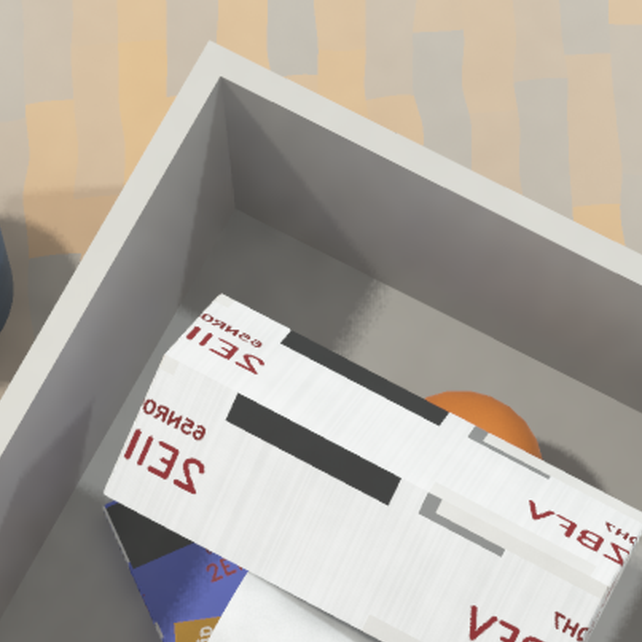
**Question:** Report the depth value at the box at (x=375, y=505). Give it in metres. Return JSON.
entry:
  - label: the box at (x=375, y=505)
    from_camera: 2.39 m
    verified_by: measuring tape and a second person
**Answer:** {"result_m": 2.39}

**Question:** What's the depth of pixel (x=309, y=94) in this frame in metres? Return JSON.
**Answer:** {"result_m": 2.51}

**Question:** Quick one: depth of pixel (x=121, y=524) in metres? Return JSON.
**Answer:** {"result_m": 2.65}

